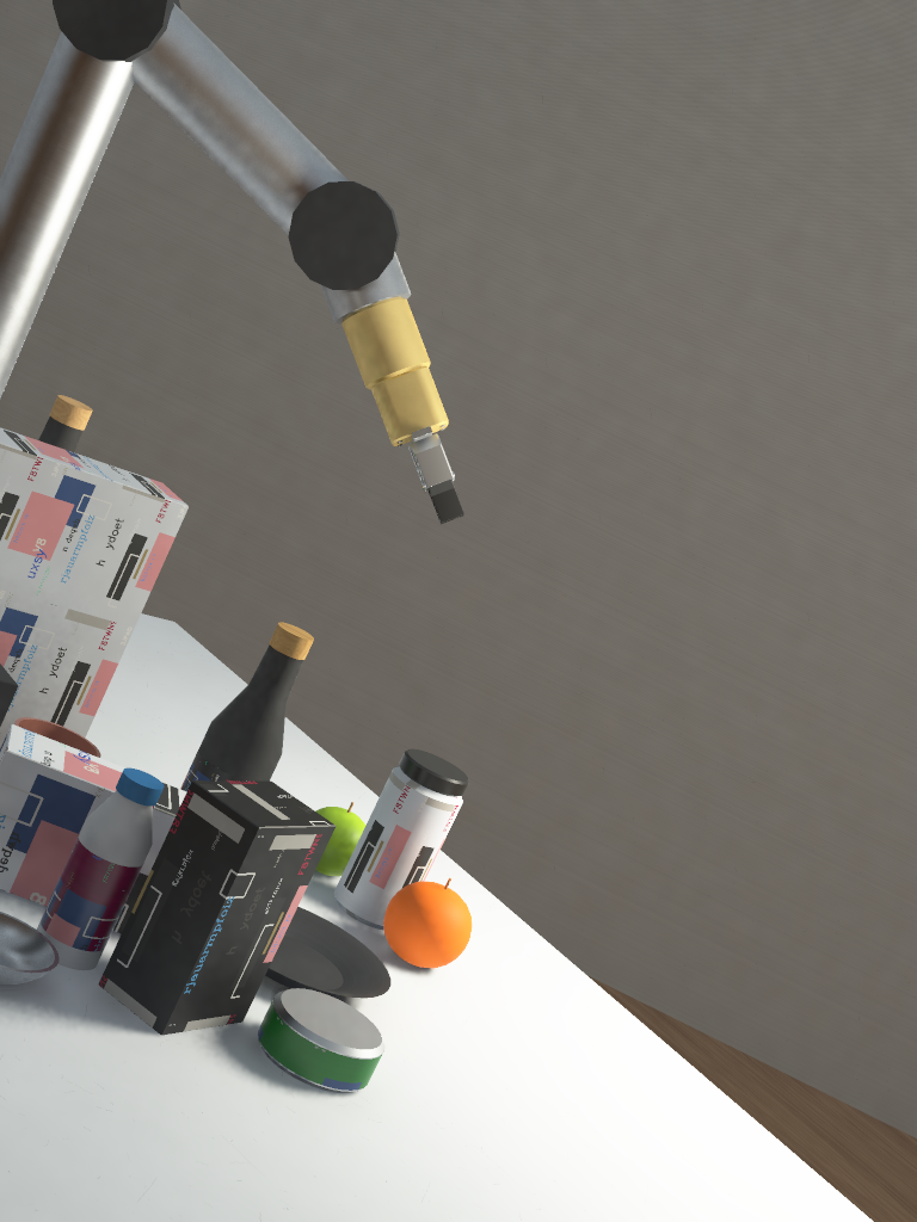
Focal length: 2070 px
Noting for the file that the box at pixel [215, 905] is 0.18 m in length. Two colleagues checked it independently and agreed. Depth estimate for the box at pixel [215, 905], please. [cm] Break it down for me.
Real span = 18.0 cm, as given
Edges: (155, 1031), (273, 783)
Span in the image = sqrt((273 - 155)^2 + (1031 - 783)^2) = 275 px
Distance = focal length * real span / span in the image = 2070 * 18.0 / 275 = 135.5 cm
